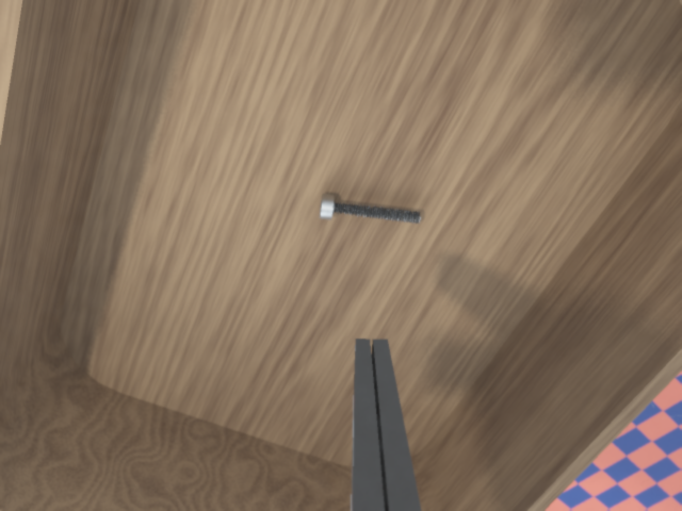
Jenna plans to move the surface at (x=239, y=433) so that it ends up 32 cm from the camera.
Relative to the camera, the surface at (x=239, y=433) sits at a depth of 30.5 cm.
